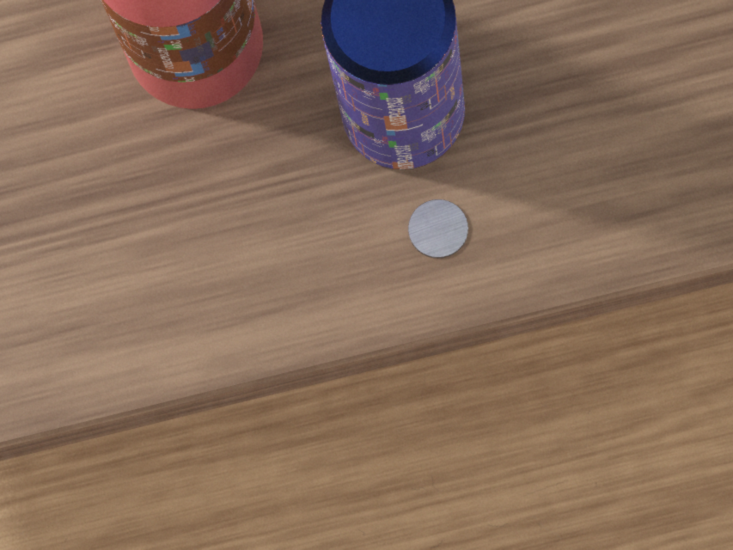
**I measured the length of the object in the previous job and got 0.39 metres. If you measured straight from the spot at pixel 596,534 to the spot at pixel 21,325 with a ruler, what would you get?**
approx. 0.72 metres

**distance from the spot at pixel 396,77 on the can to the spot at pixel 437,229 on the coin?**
approx. 0.13 metres

